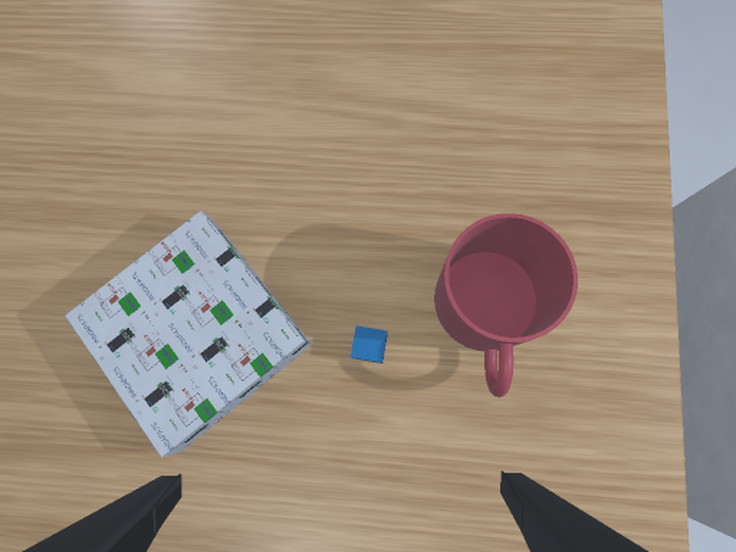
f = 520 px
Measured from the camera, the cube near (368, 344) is 17 inches away.
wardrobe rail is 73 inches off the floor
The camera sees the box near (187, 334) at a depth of 16 inches.
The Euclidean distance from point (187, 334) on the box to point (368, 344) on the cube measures 6 inches.
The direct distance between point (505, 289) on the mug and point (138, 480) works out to 14 inches.
